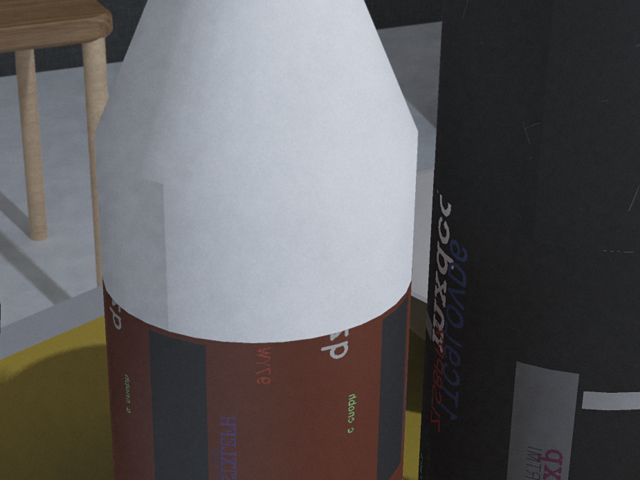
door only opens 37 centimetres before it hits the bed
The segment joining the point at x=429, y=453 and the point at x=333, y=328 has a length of 11 centimetres.
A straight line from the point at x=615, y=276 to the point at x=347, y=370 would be 7 centimetres long.
